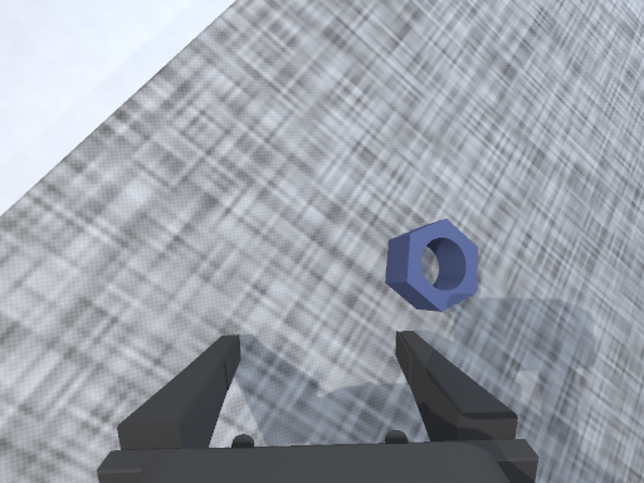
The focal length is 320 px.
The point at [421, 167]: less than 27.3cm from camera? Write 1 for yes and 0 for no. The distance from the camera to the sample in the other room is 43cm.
1
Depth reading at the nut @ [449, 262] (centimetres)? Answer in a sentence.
The depth is 16.4cm.
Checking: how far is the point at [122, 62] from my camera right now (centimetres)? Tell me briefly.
About 85cm.
